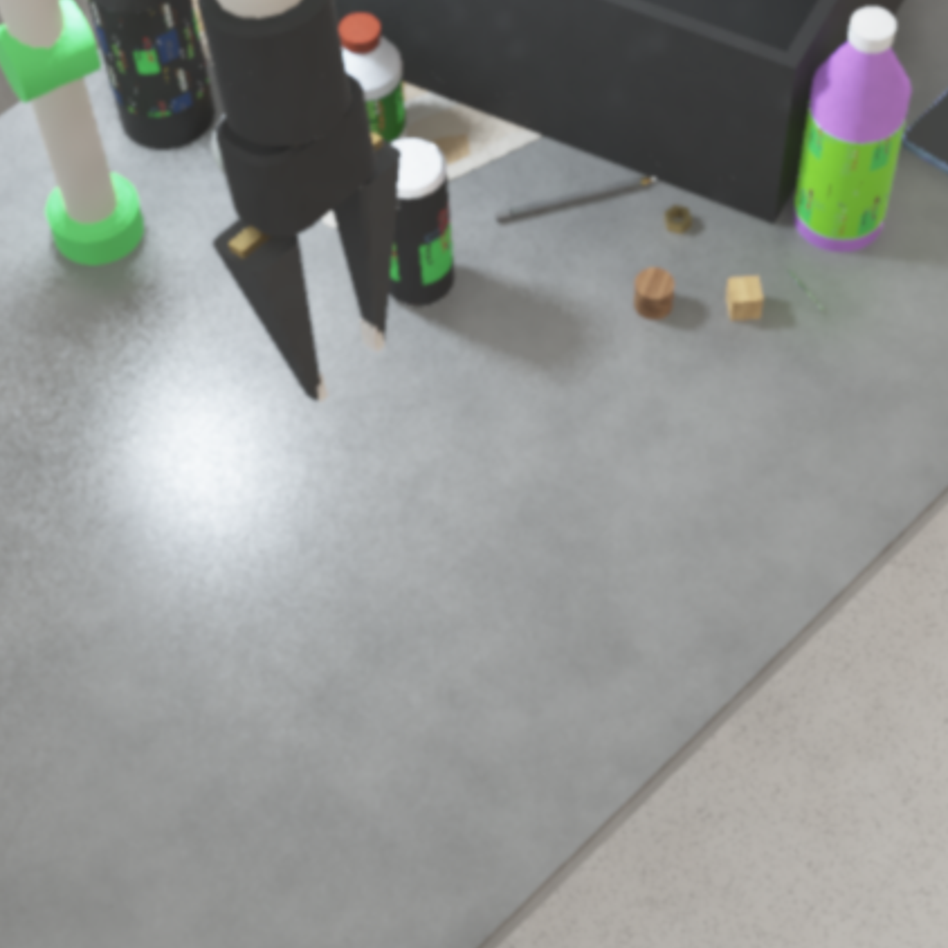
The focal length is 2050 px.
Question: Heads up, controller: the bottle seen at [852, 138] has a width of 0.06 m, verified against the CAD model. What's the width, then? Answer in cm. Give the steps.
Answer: True span = 6.0 cm (given)
Answer: 6.0 cm
